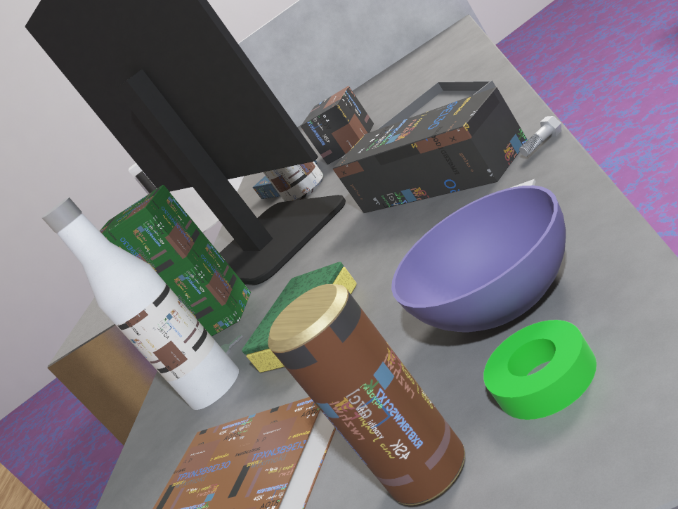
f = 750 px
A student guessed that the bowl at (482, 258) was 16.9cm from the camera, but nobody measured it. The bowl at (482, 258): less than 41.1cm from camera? no
